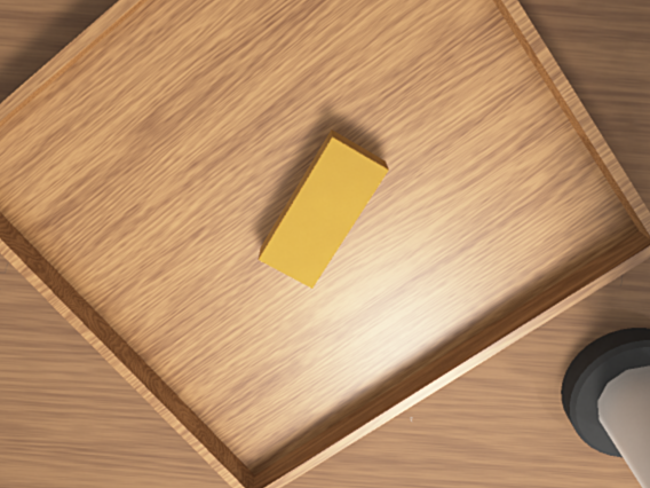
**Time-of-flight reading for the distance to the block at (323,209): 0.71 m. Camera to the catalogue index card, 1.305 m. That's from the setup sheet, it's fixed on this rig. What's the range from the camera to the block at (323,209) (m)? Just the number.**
0.71

